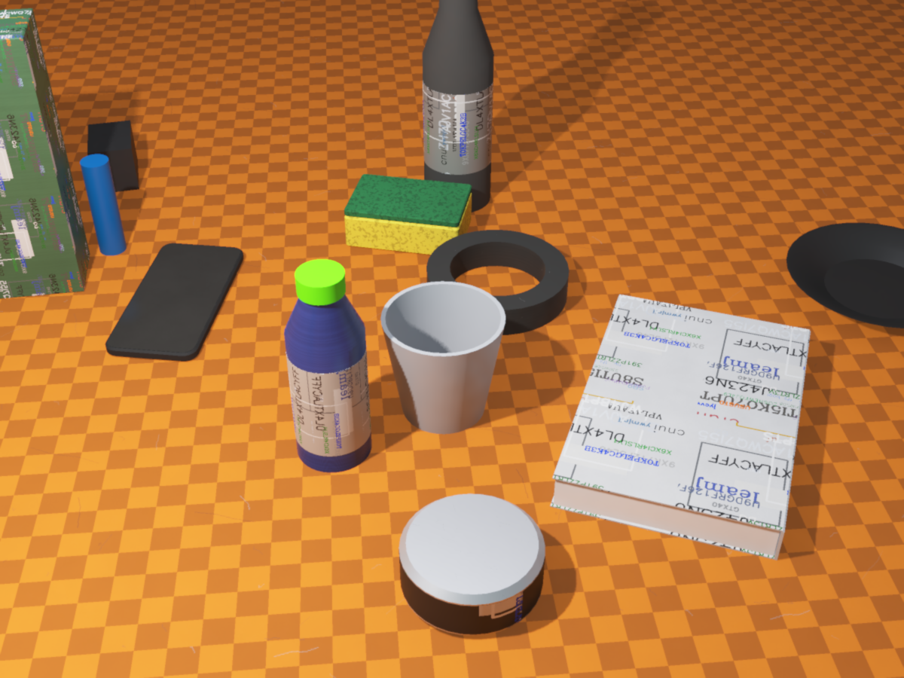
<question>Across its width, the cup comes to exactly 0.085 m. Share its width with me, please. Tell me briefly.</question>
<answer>For the cup, the width is 0.085 m.</answer>
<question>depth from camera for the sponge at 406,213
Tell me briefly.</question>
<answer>The camera sees the sponge at 406,213 at a depth of 1.075 m.</answer>
